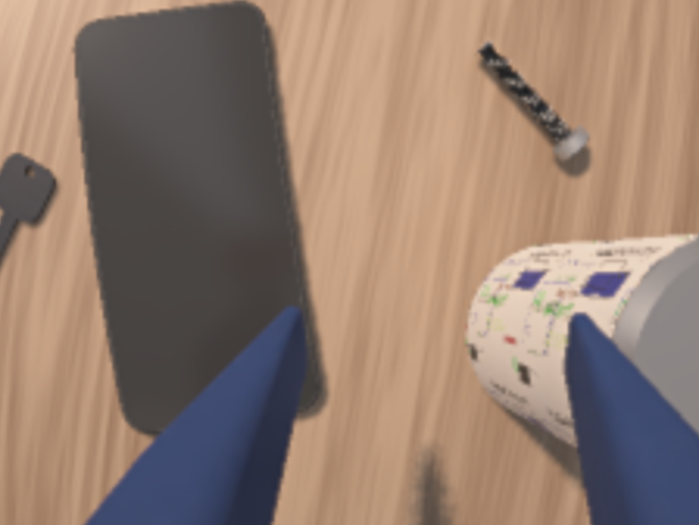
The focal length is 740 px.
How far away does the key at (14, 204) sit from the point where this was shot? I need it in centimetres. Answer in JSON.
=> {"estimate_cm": 24.9}
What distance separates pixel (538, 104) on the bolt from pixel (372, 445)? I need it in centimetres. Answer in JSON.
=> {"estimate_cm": 14}
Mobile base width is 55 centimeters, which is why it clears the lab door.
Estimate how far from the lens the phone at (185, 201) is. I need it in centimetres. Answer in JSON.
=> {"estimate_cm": 25.2}
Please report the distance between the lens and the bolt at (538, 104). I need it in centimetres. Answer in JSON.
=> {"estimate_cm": 26.4}
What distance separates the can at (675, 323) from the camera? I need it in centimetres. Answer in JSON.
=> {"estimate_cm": 15.2}
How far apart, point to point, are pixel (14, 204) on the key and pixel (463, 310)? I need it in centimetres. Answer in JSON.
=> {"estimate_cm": 16.9}
